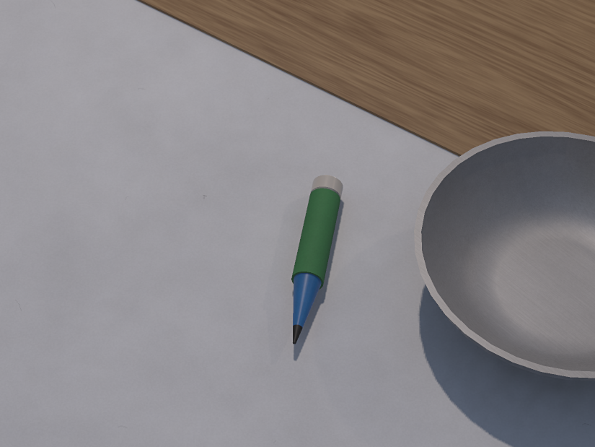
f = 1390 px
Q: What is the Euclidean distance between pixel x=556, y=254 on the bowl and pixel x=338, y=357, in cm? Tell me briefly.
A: Roughly 10.9 centimeters in a straight line.
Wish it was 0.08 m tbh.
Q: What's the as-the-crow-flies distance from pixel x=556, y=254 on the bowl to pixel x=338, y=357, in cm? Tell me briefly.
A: About 10.9 centimeters.
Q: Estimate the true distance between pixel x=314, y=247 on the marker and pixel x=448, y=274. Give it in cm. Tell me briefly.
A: Close to 5.8 centimeters.
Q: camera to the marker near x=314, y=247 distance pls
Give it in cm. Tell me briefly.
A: Estimated at 60.1 centimeters.
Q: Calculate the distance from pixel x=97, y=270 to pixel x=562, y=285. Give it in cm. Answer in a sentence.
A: That's roughly 20.1 centimeters.
